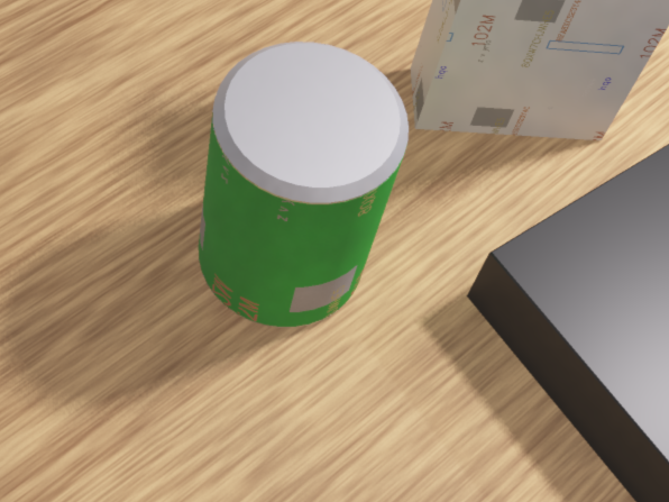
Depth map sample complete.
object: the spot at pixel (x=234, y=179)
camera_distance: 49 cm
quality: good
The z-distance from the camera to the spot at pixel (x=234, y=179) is 49 cm.
